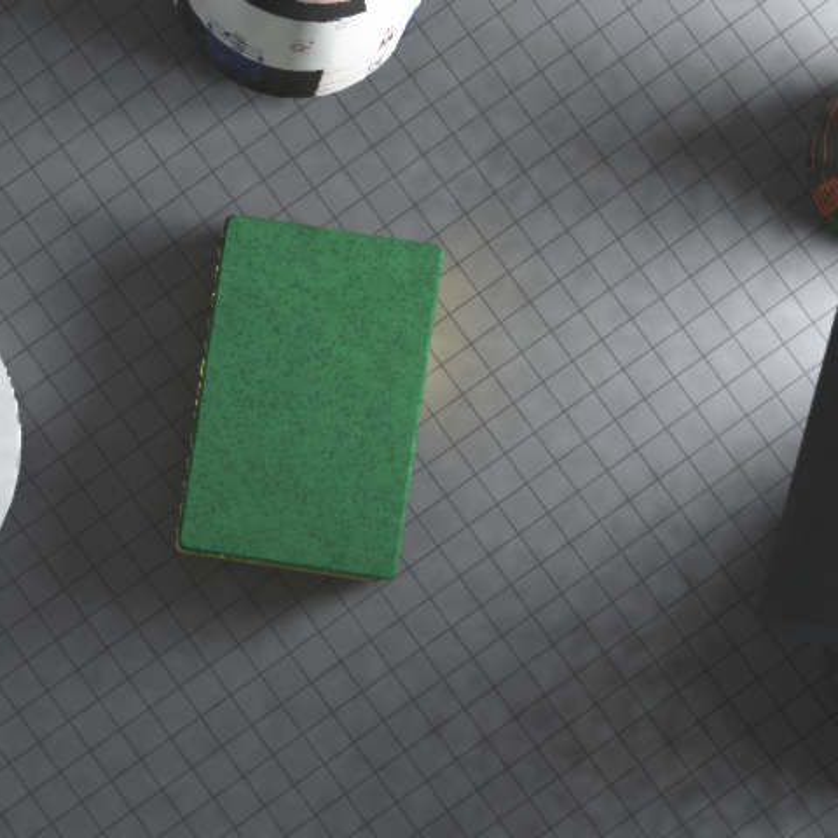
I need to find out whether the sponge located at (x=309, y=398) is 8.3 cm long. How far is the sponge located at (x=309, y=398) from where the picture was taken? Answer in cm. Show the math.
Physical size: about 8.9 cm
Edges: (284, 566), (335, 229)
Size in pixels = sqrt((335 - 284)^2 + (566 - 229)^2) = 341 px
Focal length: about 3480 px
Distance from the camera = focal length * physical size / size in pixels = 3480 * 8.9 / 341 = 90.8 cm
